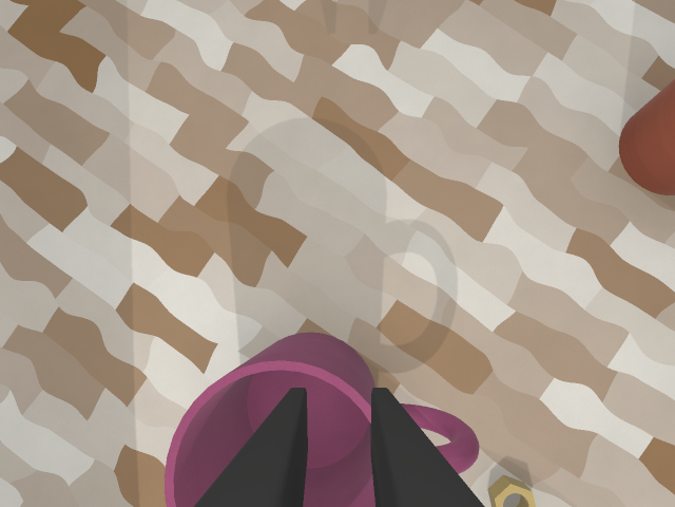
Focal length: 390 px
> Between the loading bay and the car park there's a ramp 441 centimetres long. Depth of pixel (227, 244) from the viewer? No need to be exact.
Approx. 22 centimetres
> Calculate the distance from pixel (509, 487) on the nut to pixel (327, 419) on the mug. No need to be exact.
Approx. 10 centimetres
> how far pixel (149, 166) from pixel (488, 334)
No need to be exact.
Approx. 22 centimetres
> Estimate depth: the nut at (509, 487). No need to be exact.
Approx. 20 centimetres
